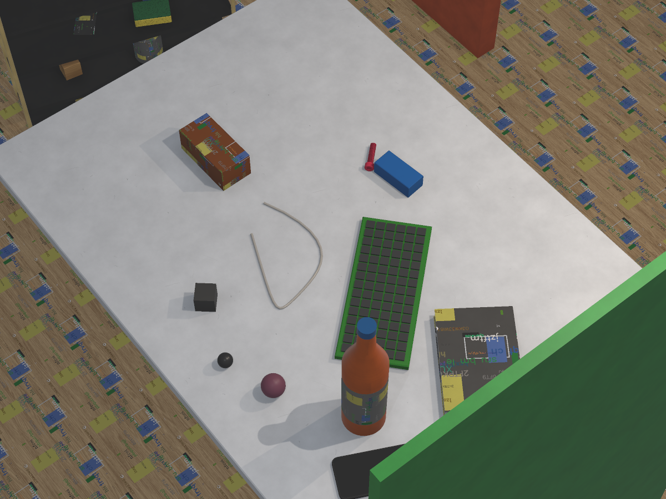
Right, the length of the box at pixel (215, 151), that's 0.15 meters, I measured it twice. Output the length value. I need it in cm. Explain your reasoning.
True size ~ 15.0 cm (as stated)
No estimate is needed, so the answer is 15.0 cm.
